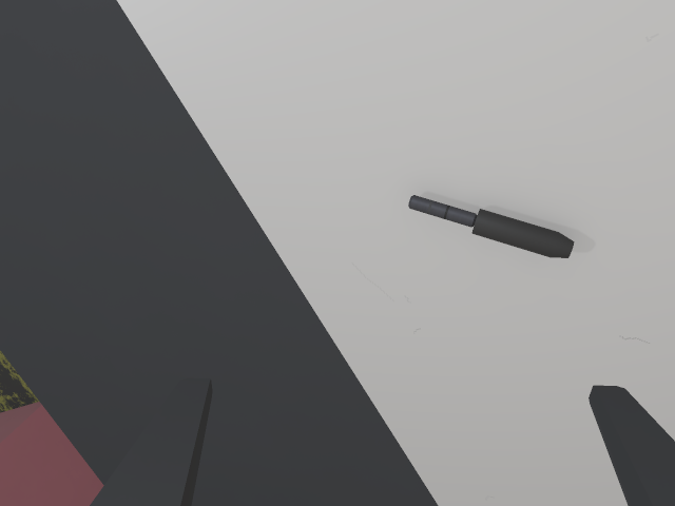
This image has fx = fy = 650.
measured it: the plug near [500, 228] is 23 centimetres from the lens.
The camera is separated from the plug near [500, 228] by 23 centimetres.
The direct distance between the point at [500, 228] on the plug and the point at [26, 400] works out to 152.2 centimetres.
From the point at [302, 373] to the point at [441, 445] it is 7.3 centimetres.
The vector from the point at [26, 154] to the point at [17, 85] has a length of 3.3 centimetres.
